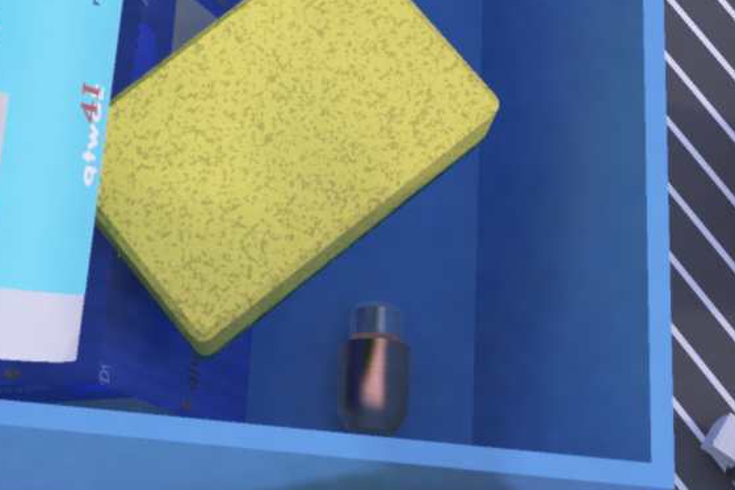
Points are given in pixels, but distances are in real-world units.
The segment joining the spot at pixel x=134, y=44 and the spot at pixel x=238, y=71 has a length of 4.5 cm.
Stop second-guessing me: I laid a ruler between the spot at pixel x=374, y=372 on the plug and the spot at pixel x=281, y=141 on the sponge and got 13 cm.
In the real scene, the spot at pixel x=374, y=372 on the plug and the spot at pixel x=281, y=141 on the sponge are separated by 13 cm, point to point.
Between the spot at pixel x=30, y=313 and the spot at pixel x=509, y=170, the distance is 23.1 cm.
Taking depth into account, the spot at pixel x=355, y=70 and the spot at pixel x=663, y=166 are 8.9 cm apart.
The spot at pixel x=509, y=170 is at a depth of 55.6 cm.
